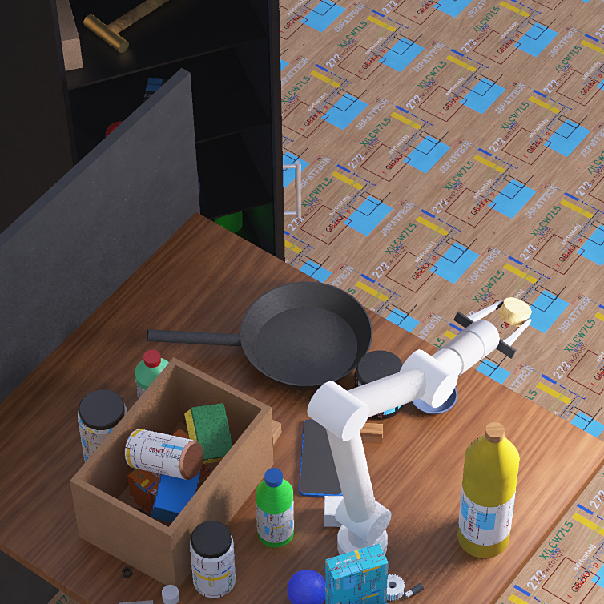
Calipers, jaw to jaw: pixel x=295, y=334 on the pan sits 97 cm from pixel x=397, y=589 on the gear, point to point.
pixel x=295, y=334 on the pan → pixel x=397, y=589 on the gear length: 97 cm
